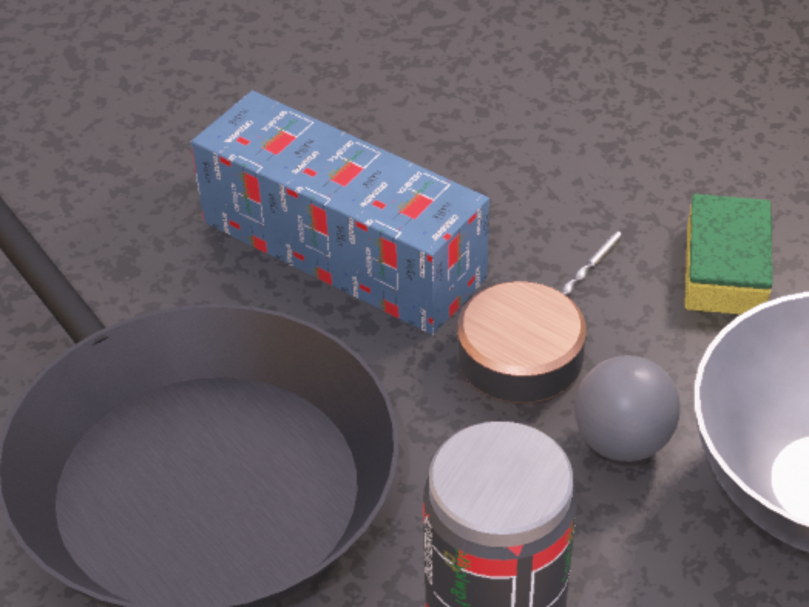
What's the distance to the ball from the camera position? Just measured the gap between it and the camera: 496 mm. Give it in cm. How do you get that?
Distance from the camera = 49.6 cm (given)
Answer: 49.6 cm
